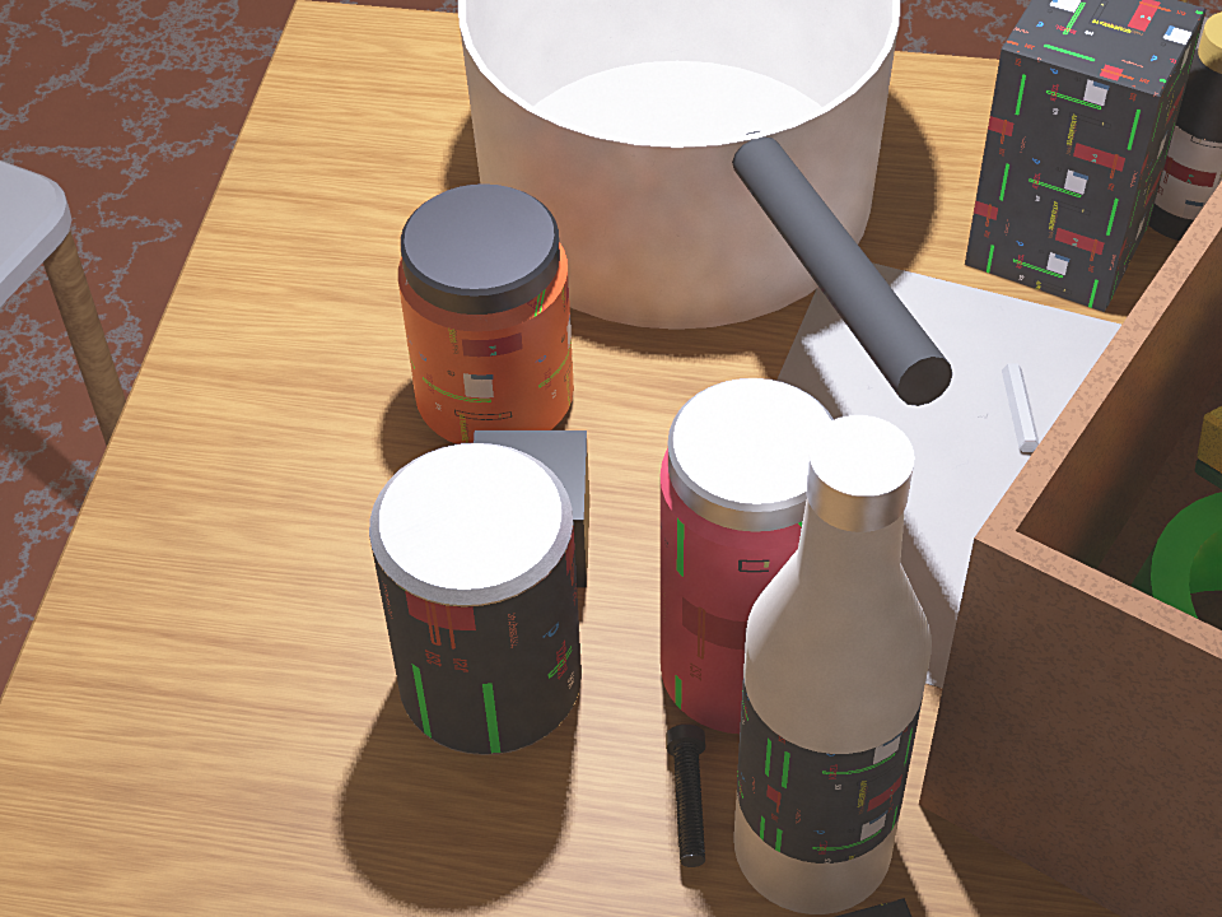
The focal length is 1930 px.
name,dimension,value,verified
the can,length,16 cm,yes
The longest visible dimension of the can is 16 cm.
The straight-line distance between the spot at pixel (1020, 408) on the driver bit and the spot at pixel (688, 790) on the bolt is 31 cm.
